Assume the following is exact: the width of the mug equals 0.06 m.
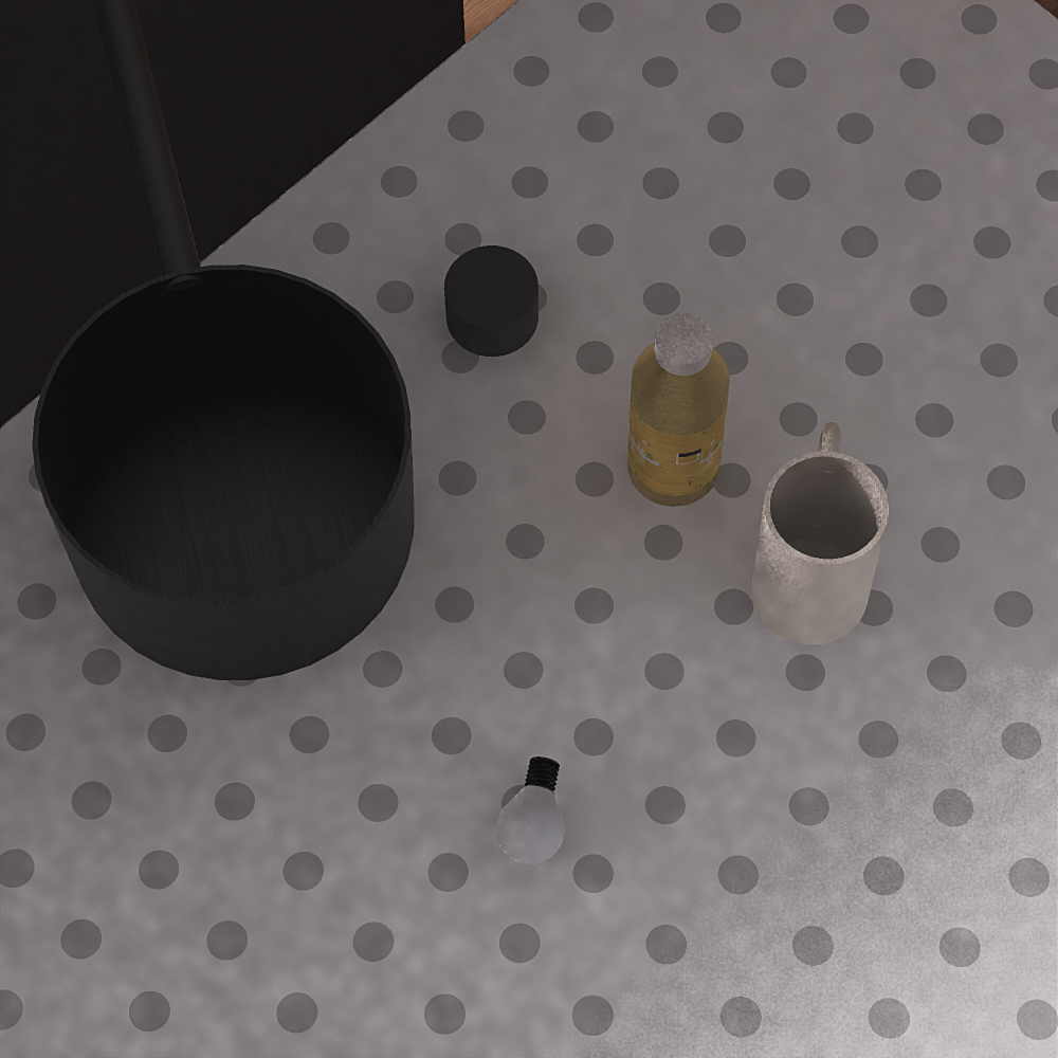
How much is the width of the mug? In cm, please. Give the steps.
True size ≈ 6.0 cm (as stated)
So the width is 6.0 cm.
